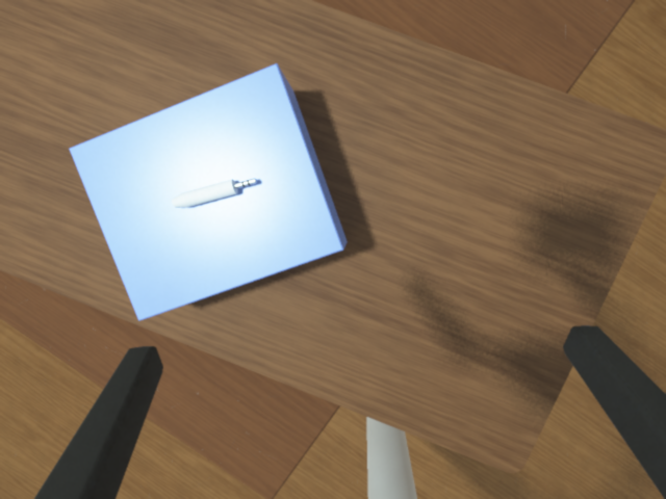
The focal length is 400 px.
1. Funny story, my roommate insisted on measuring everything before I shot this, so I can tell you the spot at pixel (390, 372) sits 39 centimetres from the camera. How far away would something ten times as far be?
390 centimetres.
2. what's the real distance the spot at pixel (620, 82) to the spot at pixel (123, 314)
166.7 centimetres.
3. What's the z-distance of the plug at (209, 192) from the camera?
29.9 centimetres.
